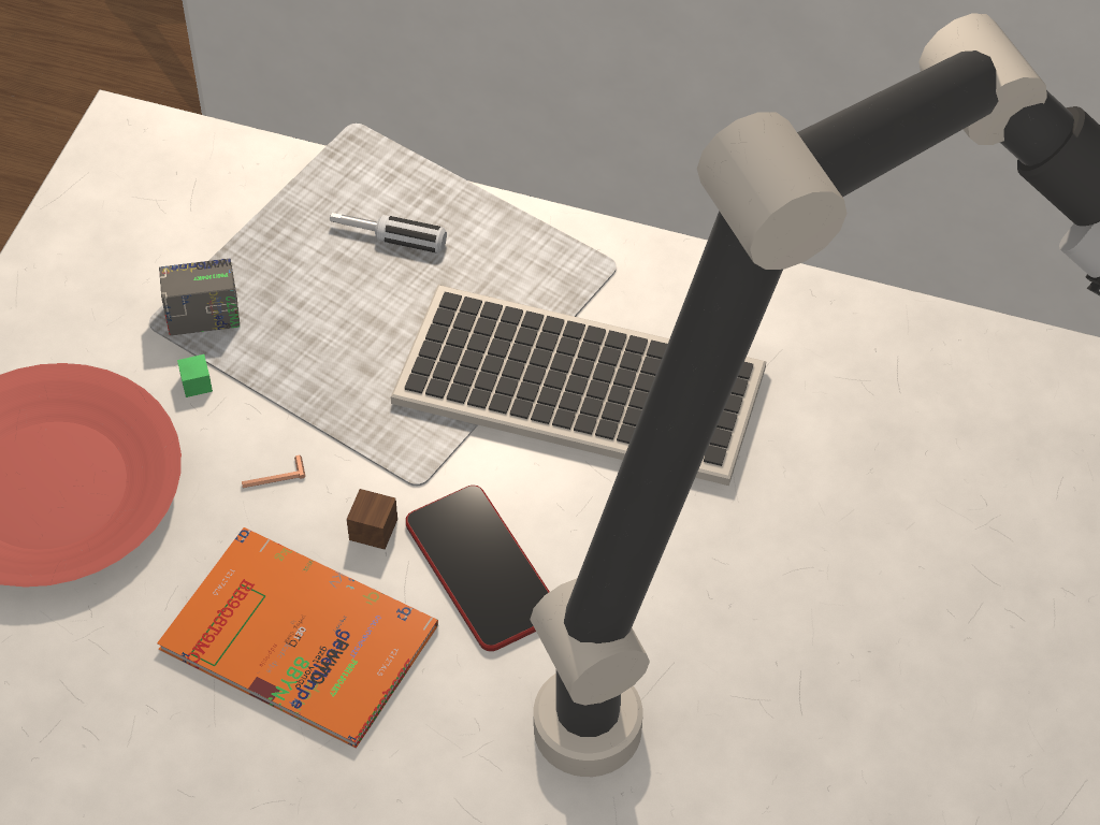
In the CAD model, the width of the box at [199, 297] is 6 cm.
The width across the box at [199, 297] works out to 6 cm.
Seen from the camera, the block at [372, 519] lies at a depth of 188 cm.
